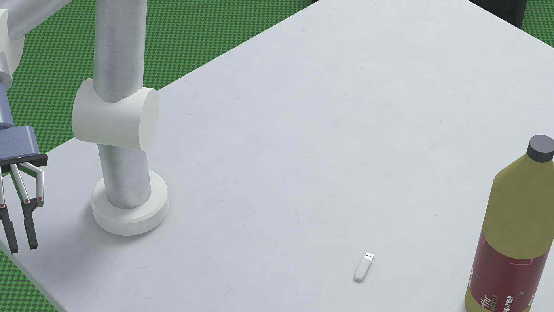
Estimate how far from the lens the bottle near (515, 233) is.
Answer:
112.5 centimeters.
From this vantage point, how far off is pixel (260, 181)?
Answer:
145.8 centimeters.
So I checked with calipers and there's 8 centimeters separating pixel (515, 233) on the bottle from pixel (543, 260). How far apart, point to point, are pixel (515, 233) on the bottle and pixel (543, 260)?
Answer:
8 centimeters.
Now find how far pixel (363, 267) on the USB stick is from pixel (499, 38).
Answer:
60.7 centimeters.
